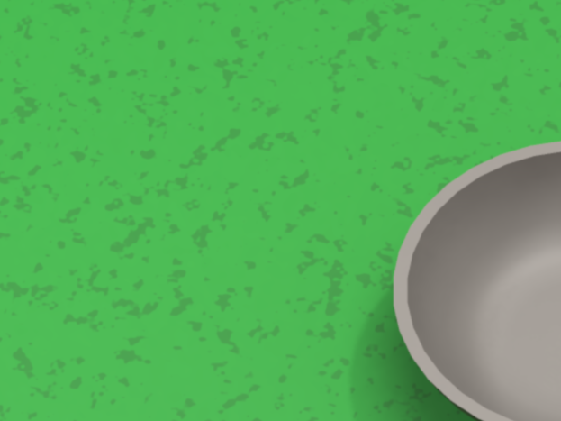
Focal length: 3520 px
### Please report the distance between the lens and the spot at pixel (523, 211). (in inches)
30.3 inches.

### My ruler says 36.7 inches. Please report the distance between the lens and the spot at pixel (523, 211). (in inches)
36.7 inches.

